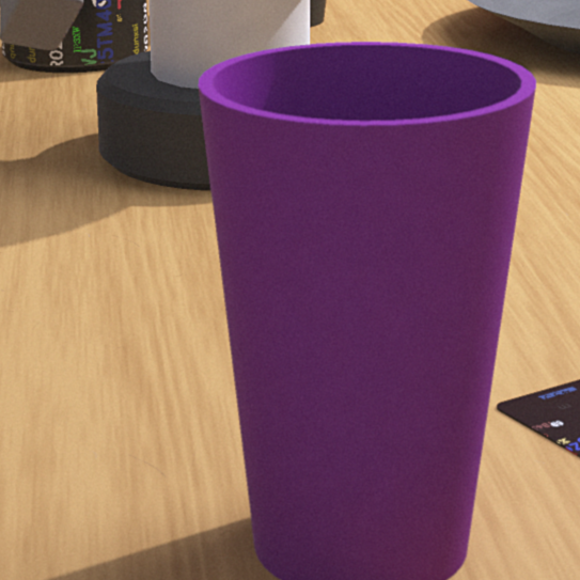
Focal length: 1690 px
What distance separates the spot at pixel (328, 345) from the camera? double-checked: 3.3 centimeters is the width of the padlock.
Approximately 34.6 centimeters.
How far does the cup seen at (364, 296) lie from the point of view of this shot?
Approximately 34 centimeters.
